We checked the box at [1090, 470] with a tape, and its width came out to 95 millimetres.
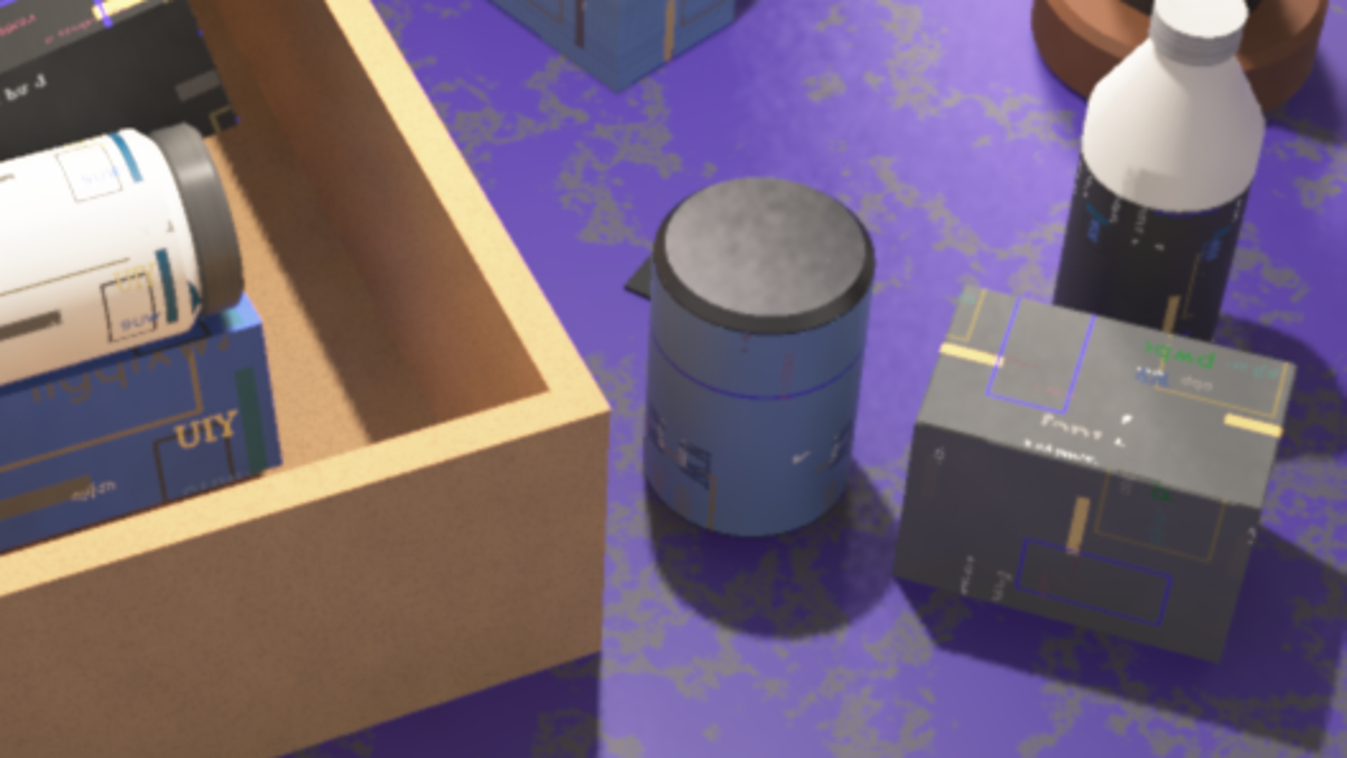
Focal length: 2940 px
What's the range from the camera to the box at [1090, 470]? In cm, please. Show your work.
Physical size ≈ 9.5 cm, as given
Edge pixels: (913, 428), (1260, 514)
Size in pixels = sqrt((1260 - 913)^2 + (514 - 428)^2) = 357 px
Distance from the camera = focal length * physical size / size in pixels = 2940 * 9.5 / 357 = 78.2 cm
